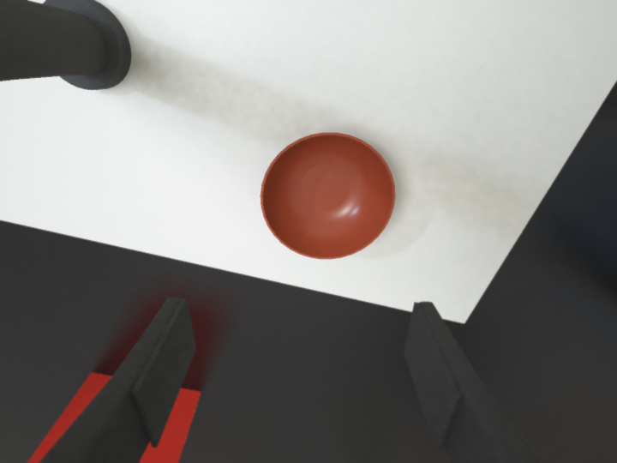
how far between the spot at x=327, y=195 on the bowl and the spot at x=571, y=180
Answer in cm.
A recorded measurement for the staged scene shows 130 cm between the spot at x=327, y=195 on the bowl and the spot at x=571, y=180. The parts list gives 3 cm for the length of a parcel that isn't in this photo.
130
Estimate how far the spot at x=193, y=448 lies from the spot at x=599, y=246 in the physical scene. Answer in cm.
241
